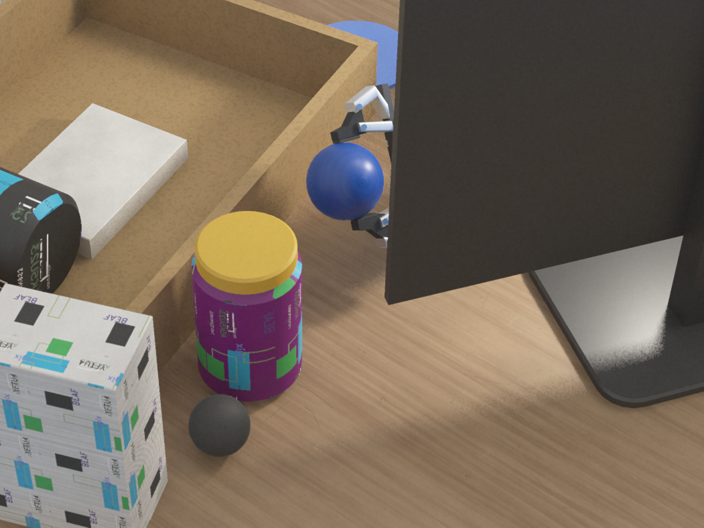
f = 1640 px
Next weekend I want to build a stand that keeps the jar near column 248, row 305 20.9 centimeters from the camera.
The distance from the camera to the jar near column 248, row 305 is 109 centimeters.
